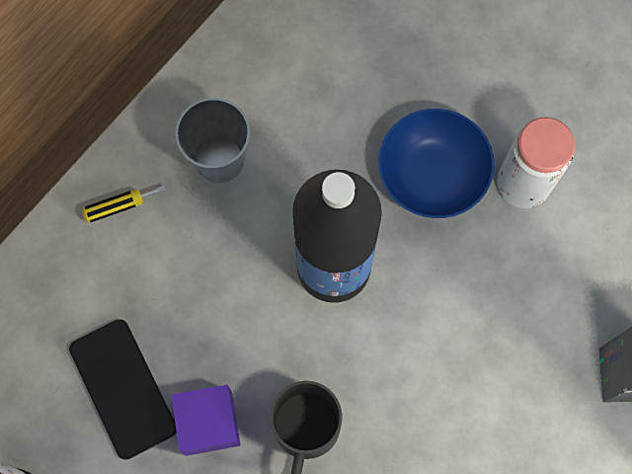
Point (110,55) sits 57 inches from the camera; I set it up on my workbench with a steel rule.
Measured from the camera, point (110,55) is 57 inches away.
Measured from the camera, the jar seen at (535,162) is 47.3 inches away.
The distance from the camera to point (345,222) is 41.4 inches.
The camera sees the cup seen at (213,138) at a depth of 53.5 inches.
